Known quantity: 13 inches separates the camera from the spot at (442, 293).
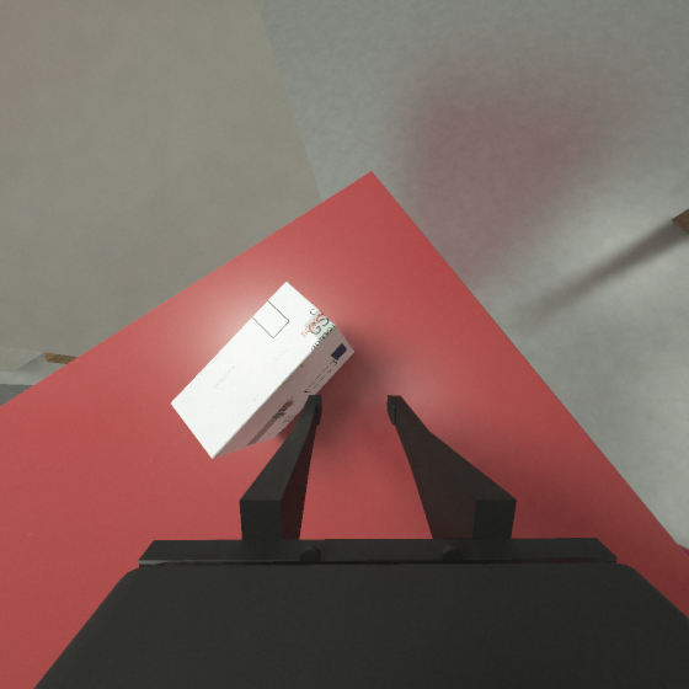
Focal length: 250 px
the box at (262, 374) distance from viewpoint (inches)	8
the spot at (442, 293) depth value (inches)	13
